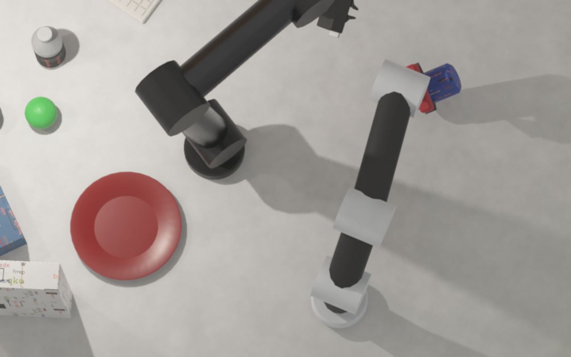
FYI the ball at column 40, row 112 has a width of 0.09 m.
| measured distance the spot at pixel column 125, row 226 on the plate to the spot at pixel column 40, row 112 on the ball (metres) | 0.4 |
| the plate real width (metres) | 0.31 |
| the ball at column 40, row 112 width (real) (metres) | 0.09 |
